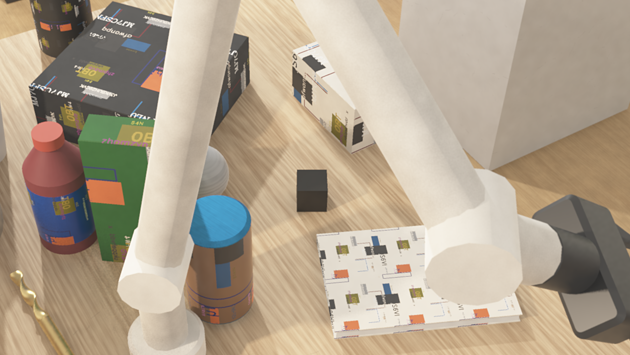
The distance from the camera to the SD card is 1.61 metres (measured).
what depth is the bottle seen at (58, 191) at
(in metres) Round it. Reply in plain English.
It's 0.92 metres away.
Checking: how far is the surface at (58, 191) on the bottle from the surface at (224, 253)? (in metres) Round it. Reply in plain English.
My estimate is 0.19 metres.
